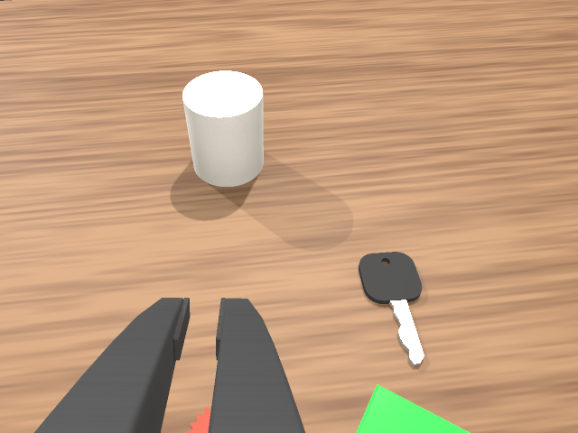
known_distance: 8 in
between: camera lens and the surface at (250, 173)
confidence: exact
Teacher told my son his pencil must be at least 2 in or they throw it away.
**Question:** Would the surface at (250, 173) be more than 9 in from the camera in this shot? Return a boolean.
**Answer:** False

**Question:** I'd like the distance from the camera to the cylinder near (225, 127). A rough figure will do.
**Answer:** 7 in.

